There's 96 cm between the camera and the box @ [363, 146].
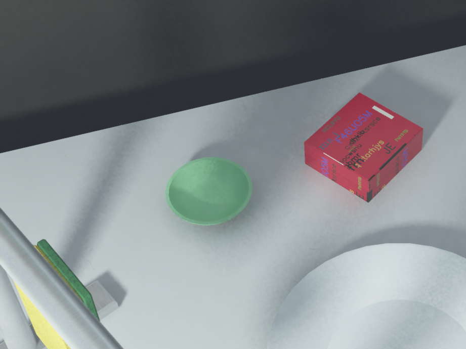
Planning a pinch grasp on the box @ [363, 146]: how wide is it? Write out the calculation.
Distance = 96.0 cm (your figure)
Opposite edges: (329, 178), (395, 113)
Apparent span = √((395 - 329)² + (178 - 113)²) = 93 px
Focal length ≈ 1040 px
True span = distance × apparent span / focal length = 96.0 × 93 / 1040 = 8.6 cm
